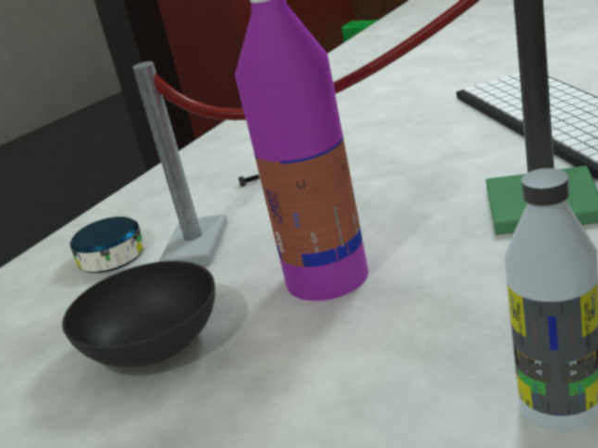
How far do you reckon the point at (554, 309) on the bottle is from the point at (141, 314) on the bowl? 45.2 centimeters
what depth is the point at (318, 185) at 77.7 centimeters
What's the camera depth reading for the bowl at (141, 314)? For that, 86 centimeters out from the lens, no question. 86 centimeters
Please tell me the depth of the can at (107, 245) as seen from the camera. 96.6 centimeters
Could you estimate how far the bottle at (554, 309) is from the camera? 56 centimeters
